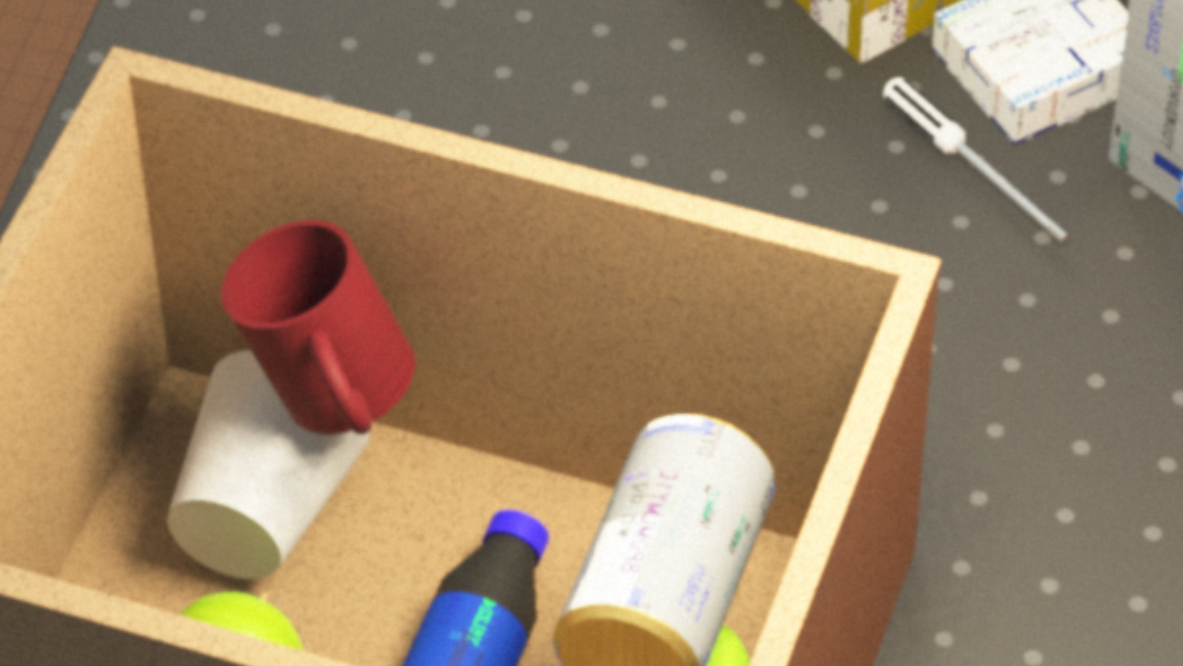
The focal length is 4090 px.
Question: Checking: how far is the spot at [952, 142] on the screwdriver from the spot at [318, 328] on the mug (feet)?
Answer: 1.4 feet

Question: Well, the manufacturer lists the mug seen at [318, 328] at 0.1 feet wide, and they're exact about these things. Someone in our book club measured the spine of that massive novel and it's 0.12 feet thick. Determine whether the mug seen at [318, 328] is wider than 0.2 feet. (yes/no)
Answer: No

